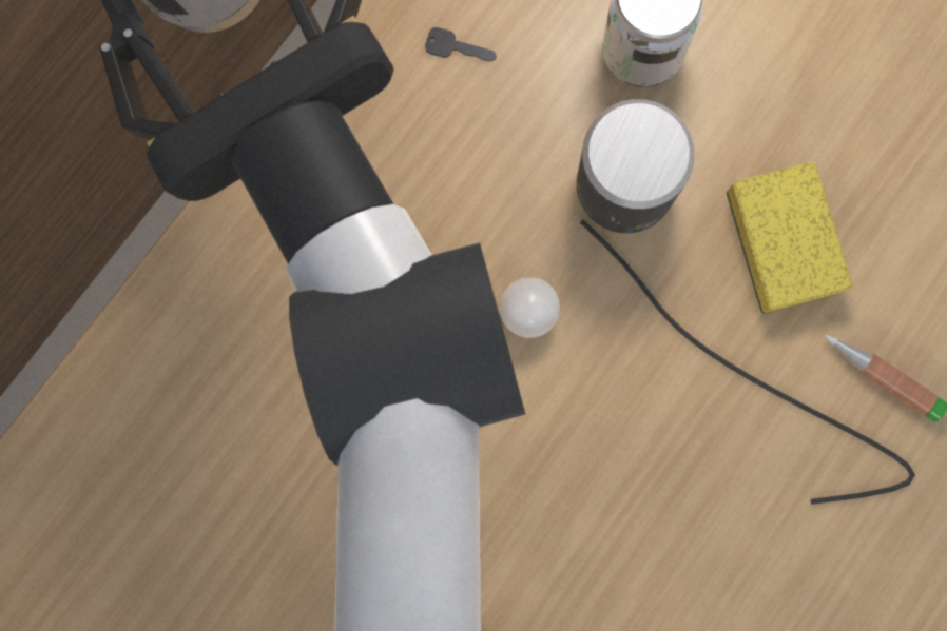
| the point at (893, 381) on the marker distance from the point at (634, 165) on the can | 25.3 centimetres. |
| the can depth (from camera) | 78.4 centimetres. |
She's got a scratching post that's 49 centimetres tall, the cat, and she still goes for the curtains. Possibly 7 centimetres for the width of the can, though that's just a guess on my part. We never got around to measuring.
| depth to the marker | 85.4 centimetres. |
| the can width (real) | 7.1 centimetres. |
